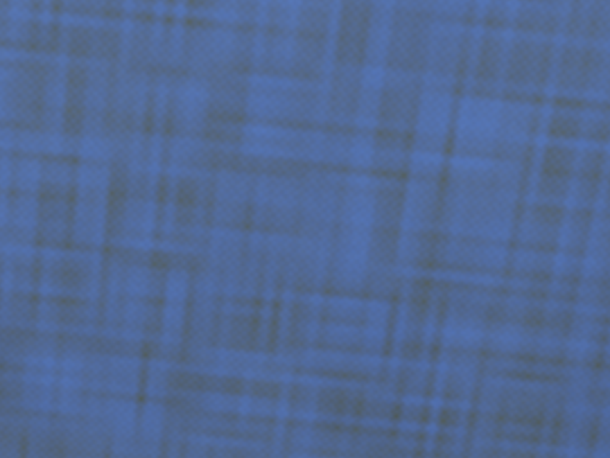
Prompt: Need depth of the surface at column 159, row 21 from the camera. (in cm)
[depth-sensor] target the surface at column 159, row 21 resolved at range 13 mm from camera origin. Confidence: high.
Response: Roughly 13 centimeters. The 13 mm figure must have the wrong number or unit.

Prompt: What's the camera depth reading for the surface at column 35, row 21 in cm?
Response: 12.9 centimeters

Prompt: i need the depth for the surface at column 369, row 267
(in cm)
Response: 14 centimeters

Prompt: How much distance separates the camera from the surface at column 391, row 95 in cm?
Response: 13.5 centimeters

